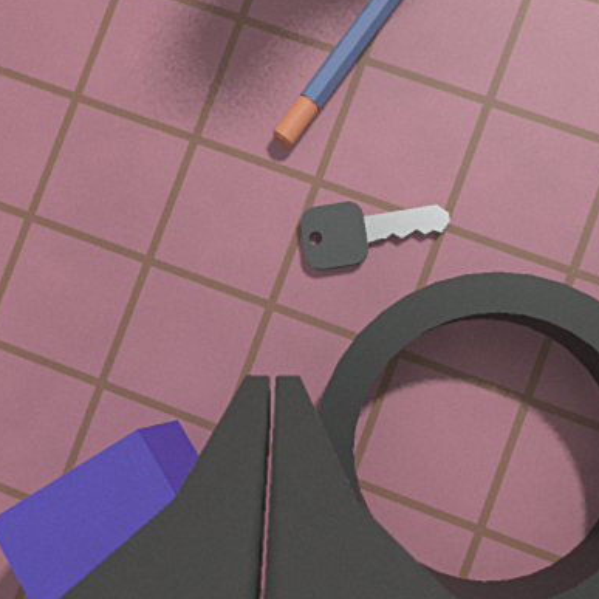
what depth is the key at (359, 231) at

about 23cm

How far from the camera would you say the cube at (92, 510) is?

about 18.7cm

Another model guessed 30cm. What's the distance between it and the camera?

about 18.7cm

